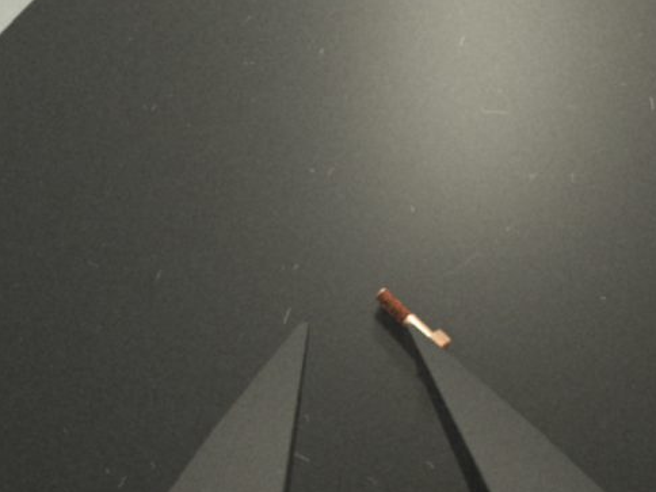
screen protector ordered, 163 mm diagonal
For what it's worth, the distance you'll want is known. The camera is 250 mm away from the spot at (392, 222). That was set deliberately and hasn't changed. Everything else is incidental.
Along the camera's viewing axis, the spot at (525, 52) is 273 mm out.
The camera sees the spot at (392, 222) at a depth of 250 mm.
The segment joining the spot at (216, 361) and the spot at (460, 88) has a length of 288 mm.
